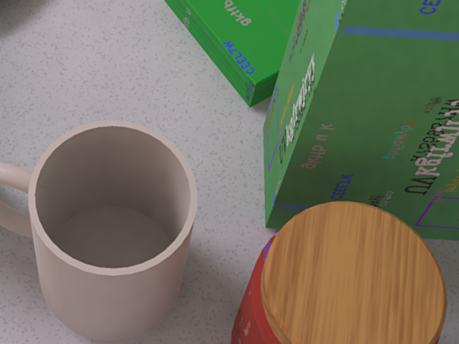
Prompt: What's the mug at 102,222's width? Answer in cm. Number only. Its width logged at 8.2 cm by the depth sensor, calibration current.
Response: 8.2

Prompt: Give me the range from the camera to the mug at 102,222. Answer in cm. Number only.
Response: 49.6

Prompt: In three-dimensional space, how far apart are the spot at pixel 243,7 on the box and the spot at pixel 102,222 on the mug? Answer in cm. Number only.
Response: 14.9

